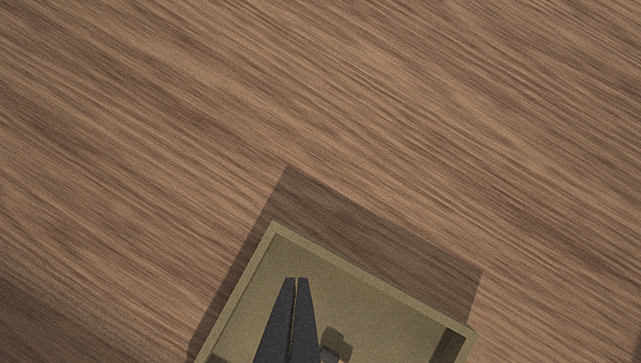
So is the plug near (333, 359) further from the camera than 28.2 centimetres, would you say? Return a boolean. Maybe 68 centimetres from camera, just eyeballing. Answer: true
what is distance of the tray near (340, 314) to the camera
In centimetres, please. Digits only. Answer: 39.4
